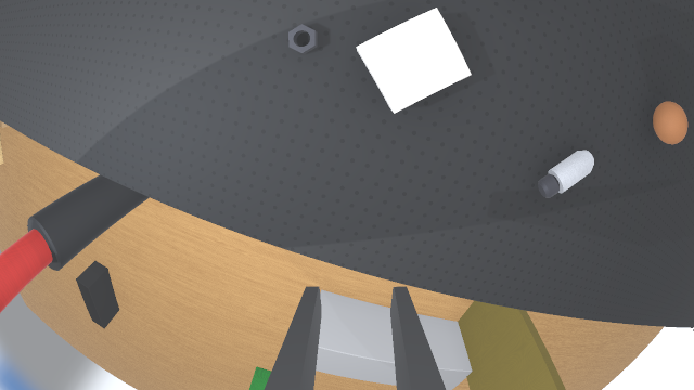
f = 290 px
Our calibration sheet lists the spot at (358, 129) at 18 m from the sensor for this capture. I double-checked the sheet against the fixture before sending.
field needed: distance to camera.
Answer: Roughly 17.9 cm. The 18 m figure must have the wrong number or unit.
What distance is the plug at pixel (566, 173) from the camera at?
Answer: around 16.3 cm
